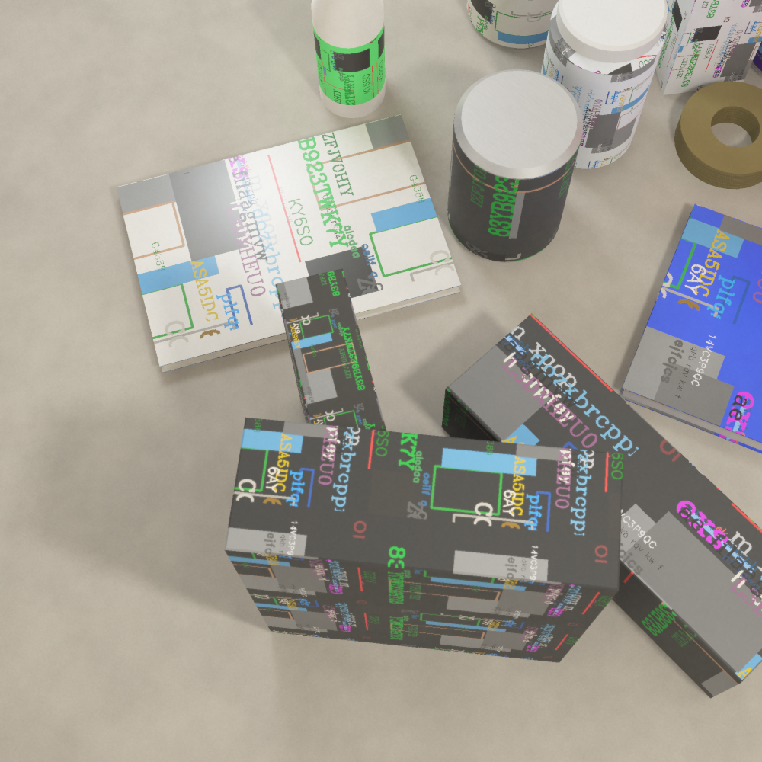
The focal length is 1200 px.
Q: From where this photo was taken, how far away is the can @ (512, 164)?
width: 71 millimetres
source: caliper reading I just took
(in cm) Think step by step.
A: Actual span ≈ 7.1 cm (your figure)
Edge pixels: (452, 151), (570, 180)
Span in the image = √((570 - 452)² + (180 - 151)²) = 122 px
Distance = focal length · actual span / span in the image = 1200 · 7.1 / 122 = 69.8 cm
